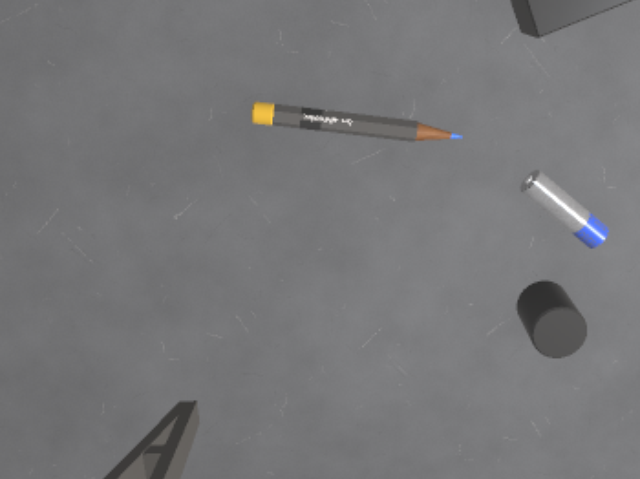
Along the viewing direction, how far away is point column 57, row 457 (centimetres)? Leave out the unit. 44
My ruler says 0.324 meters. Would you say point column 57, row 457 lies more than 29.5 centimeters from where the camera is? Yep.
